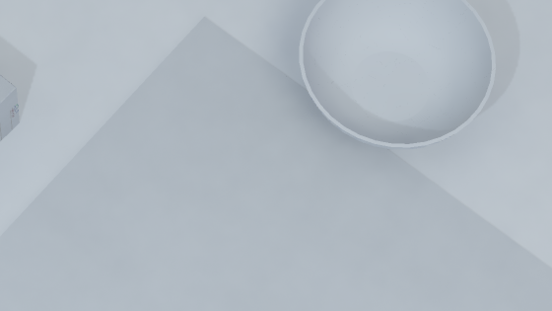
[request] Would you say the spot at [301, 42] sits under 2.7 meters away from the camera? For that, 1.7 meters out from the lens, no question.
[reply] Yes
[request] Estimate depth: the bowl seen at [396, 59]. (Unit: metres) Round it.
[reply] 1.8
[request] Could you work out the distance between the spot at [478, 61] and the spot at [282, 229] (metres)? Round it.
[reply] 0.2
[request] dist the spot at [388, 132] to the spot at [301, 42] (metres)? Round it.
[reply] 0.1
